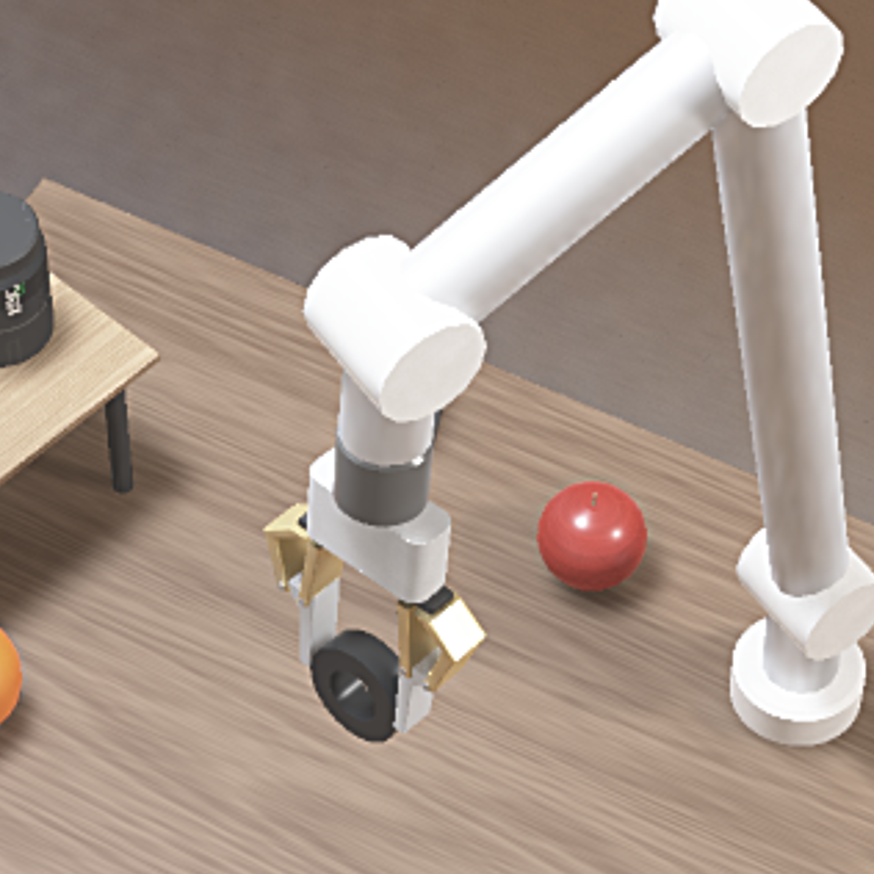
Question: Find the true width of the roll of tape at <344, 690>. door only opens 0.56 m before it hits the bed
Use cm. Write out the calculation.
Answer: Distance ≈ 188.6 cm
Edges: (324, 646), (394, 716)
Size in the image = √((394 - 324)² + (716 - 646)²) = 99 px
Focal length ≈ 3580 px
Actual size = distance · size in the image / focal length = 188.6 · 99 / 3580 = 5.2 cm
